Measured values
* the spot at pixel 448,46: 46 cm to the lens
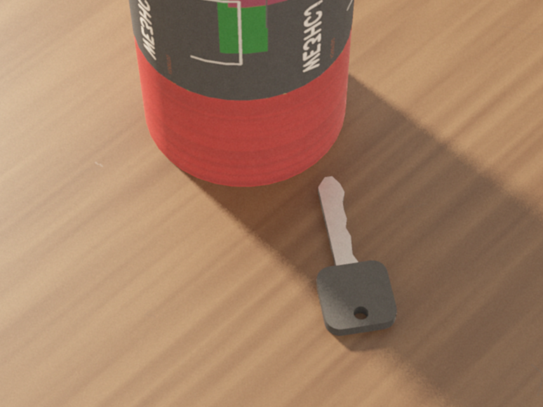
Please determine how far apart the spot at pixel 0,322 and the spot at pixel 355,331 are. Approx. 11.2 cm
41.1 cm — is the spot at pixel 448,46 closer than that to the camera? No
